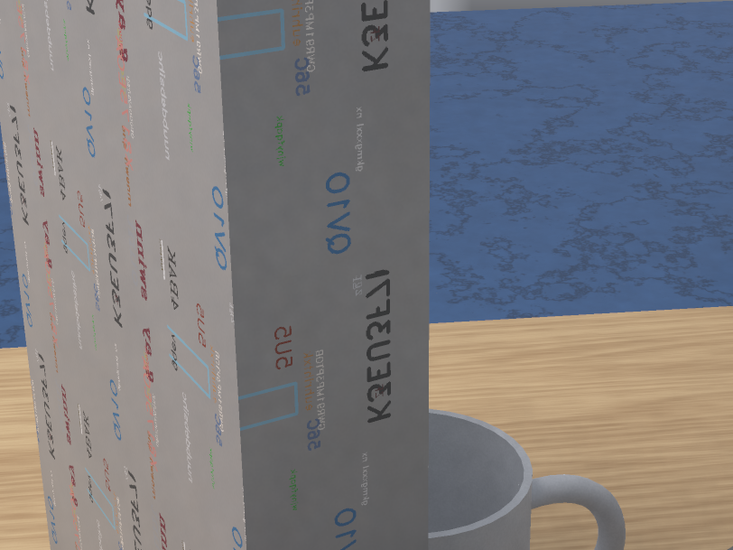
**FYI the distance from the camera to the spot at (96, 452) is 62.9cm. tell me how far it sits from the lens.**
62.9cm

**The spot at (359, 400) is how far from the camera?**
Around 48.2cm

